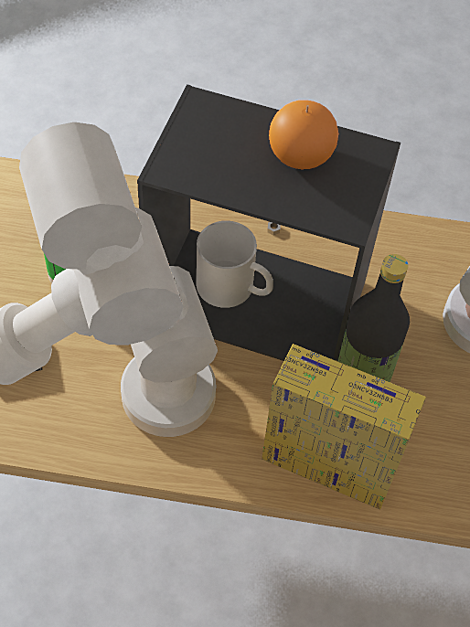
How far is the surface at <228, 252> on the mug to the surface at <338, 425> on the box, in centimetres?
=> 41
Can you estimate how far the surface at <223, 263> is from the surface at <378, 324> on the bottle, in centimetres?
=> 36
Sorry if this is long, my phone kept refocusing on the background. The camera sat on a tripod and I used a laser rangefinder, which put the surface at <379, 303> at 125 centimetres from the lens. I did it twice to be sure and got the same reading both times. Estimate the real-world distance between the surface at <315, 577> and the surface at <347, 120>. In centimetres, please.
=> 123
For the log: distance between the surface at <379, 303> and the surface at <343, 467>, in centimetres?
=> 22
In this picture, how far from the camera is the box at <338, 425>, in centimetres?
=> 122
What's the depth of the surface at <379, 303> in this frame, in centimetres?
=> 125
